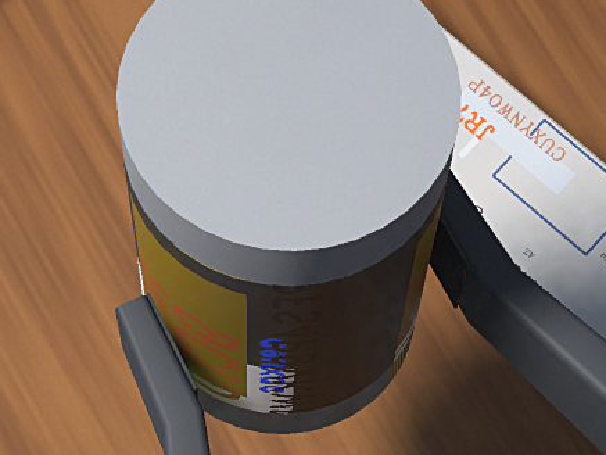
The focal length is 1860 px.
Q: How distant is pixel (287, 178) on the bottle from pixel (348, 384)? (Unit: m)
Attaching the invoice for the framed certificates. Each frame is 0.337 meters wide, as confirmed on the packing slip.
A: 0.077
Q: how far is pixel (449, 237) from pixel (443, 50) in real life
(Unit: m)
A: 0.06
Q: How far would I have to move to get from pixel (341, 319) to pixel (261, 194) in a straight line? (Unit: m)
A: 0.039
